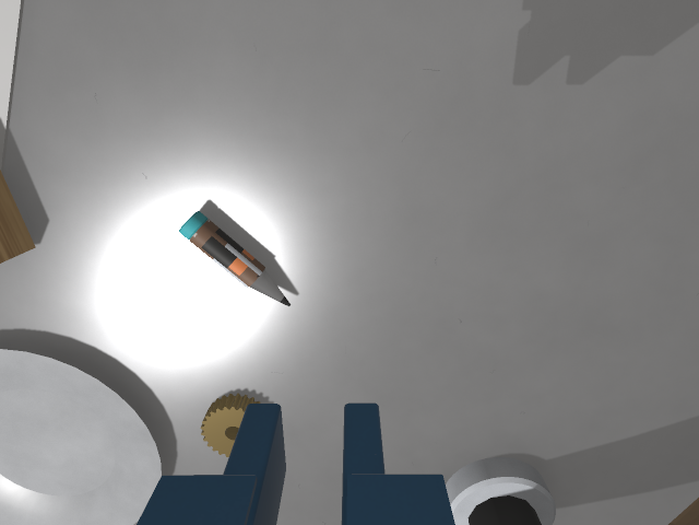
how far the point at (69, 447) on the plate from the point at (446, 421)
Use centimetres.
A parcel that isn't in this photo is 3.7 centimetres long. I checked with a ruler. 30.9 centimetres
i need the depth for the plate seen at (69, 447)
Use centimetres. 33.5 centimetres
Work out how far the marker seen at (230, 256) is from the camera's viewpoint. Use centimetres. 26 centimetres
